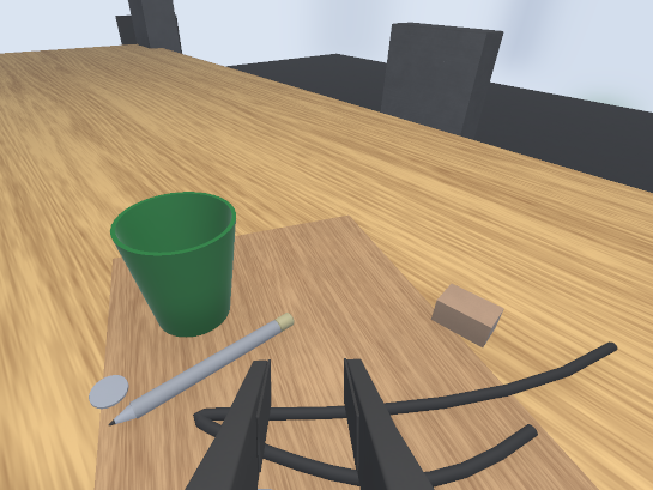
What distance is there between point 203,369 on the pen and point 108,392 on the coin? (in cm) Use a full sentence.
The direct distance between point 203,369 on the pen and point 108,392 on the coin works out to 6 cm.

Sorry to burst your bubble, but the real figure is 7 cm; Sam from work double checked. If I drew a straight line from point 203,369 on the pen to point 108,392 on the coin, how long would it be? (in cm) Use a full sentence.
The 3D distance between point 203,369 on the pen and point 108,392 on the coin comes to 7 cm.

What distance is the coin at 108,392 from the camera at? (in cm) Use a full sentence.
The camera sees the coin at 108,392 at a depth of 27 cm.

